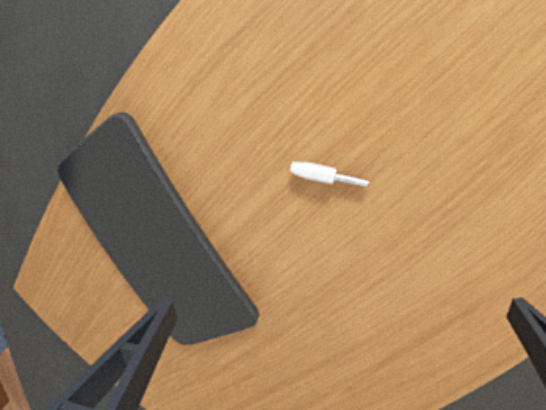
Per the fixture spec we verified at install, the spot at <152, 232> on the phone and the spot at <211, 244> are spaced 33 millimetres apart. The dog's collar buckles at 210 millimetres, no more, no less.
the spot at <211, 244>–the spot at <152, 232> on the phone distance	33 millimetres.
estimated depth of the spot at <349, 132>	154 millimetres.
